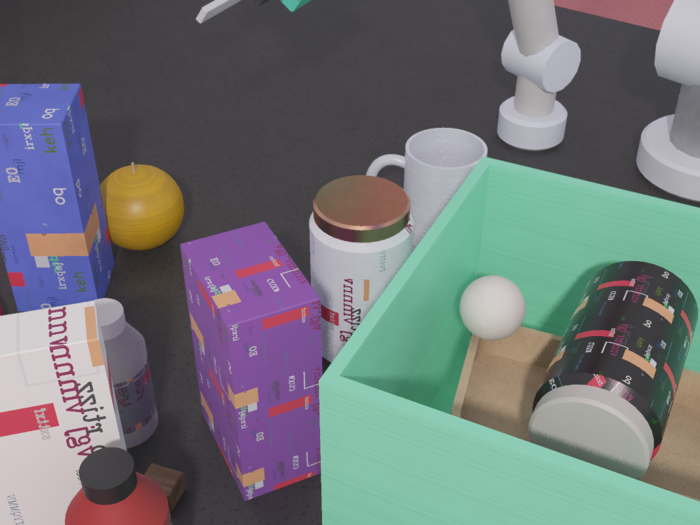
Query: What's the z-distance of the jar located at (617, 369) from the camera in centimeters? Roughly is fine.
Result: 53 cm.
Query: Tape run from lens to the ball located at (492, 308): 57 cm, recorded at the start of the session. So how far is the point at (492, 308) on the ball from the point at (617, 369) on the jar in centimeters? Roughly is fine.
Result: 9 cm.
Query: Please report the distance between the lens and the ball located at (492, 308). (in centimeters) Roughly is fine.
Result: 57 cm.
